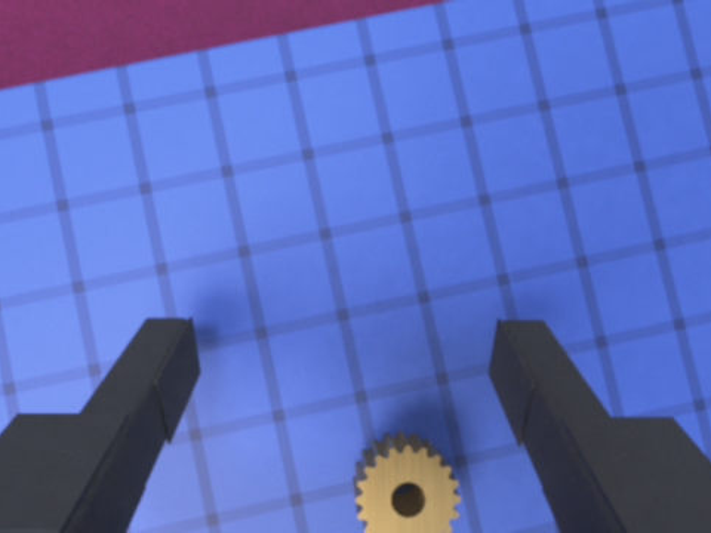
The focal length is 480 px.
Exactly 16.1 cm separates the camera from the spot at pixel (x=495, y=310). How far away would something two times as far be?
32.2 cm
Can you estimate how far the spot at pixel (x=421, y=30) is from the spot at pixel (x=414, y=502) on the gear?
Approx. 15.5 cm
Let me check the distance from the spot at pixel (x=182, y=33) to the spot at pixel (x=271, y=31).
Approx. 19.9 cm
